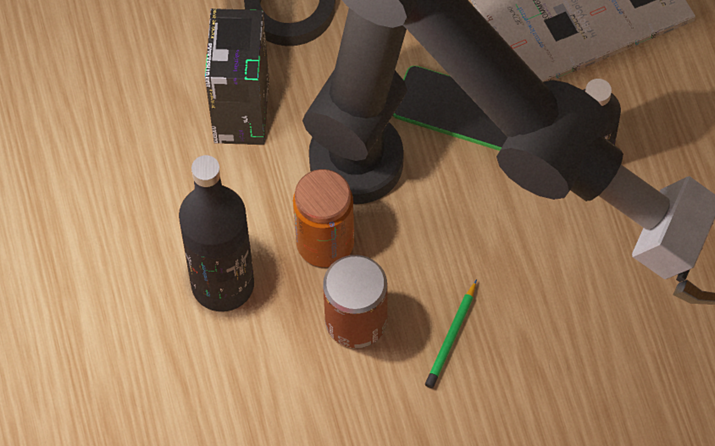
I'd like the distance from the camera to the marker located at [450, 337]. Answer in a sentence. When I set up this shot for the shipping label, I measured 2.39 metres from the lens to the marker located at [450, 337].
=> The depth at the marker located at [450, 337] is 2.39 metres.
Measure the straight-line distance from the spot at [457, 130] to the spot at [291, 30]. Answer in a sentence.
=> The 3D distance between the spot at [457, 130] and the spot at [291, 30] comes to 0.21 metres.
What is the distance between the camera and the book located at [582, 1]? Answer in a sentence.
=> The book located at [582, 1] sits 2.56 metres from the camera.
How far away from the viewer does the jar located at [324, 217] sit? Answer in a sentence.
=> The distance from the camera to the jar located at [324, 217] is 2.34 metres.
